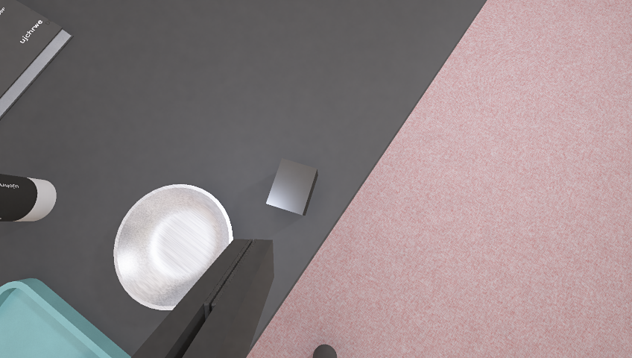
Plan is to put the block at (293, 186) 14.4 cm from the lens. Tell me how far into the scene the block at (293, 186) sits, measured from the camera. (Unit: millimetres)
186 millimeters

